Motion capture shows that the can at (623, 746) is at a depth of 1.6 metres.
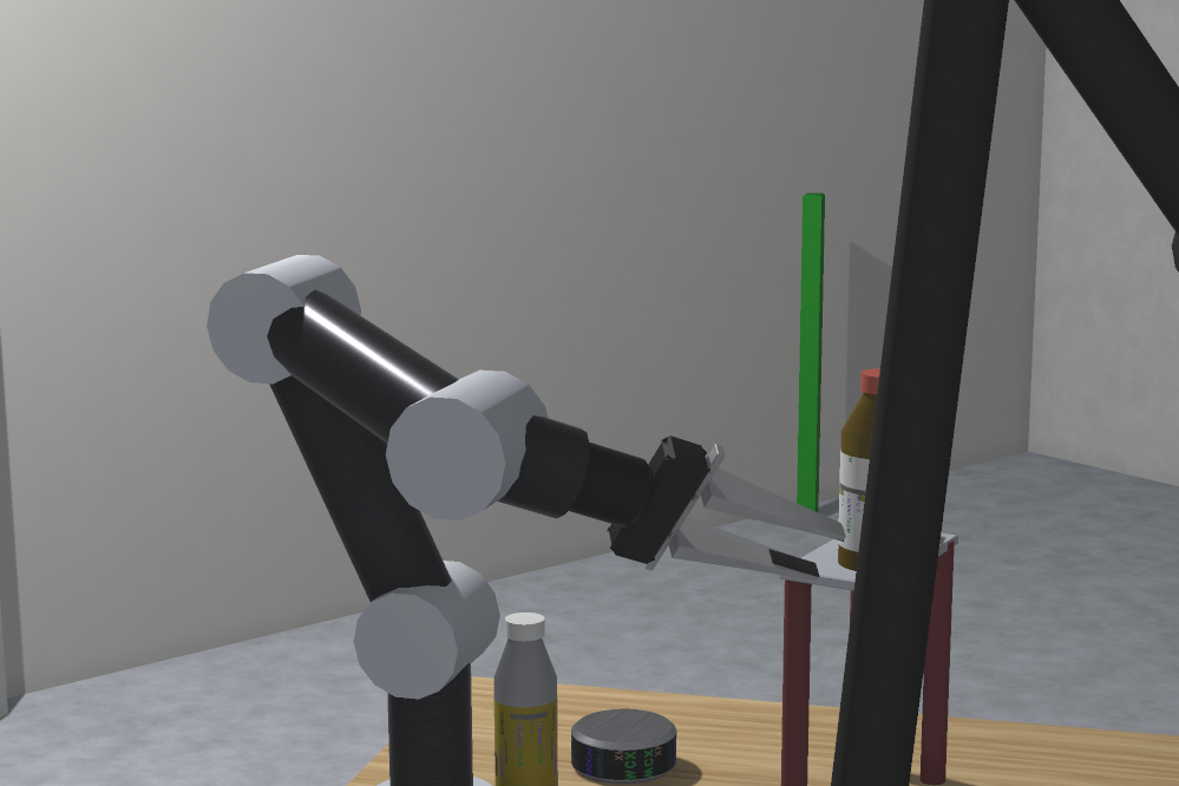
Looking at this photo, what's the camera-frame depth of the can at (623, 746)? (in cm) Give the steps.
Depth = 160.0 cm (given)
No estimate is needed, so the answer is 160.0 cm.
